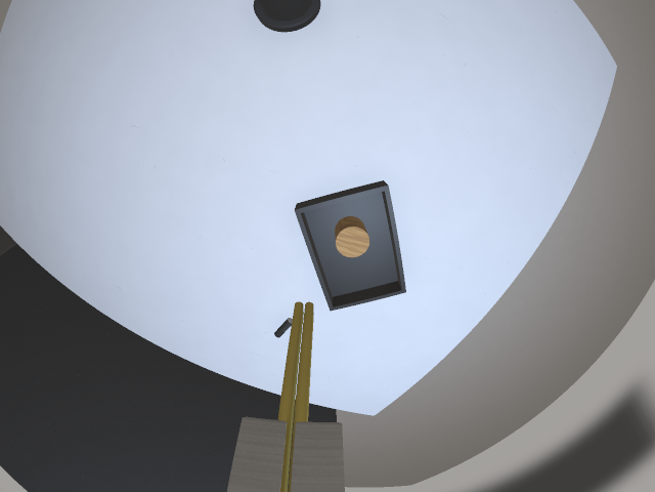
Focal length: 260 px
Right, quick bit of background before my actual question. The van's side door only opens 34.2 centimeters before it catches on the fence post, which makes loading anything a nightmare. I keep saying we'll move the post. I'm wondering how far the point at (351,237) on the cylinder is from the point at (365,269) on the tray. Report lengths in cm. 9.2 centimeters
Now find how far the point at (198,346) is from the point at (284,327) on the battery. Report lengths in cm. 24 centimeters
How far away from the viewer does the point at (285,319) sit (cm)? 47.6 centimeters
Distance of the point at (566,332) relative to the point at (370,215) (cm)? 260.3 centimeters
